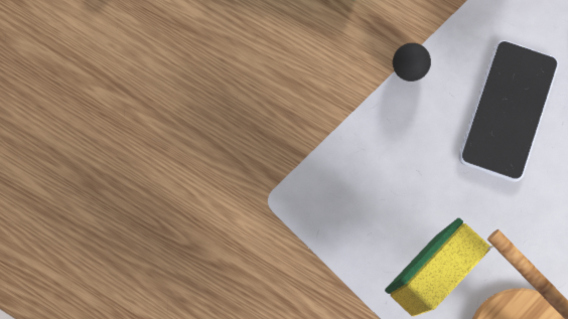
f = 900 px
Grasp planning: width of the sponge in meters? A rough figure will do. Roughly 0.04 meters.
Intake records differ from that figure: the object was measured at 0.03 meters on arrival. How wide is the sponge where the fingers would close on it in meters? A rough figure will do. You said it's 0.03 meters.
